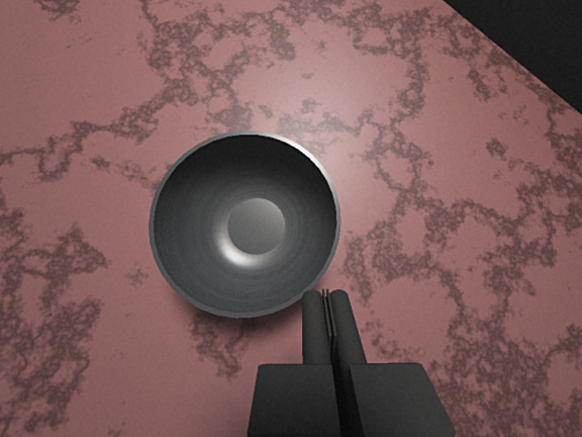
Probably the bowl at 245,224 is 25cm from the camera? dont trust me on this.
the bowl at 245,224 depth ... 19.5cm.
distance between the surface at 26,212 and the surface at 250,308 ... 21.2cm.
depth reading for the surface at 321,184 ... 16.7cm.
